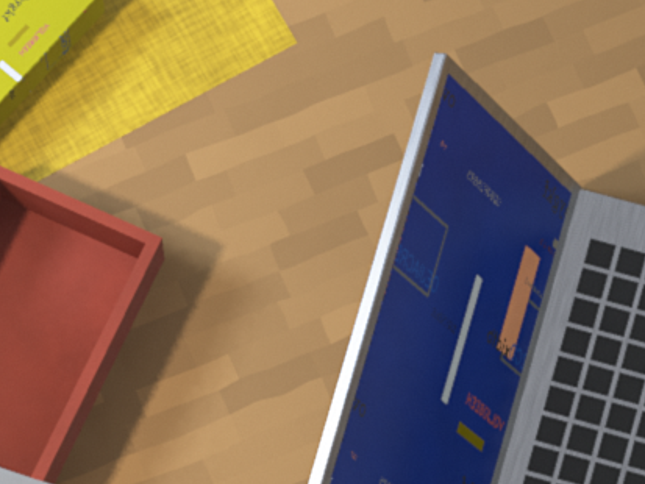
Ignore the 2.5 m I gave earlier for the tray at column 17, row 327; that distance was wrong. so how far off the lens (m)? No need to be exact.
Around 2.4 m
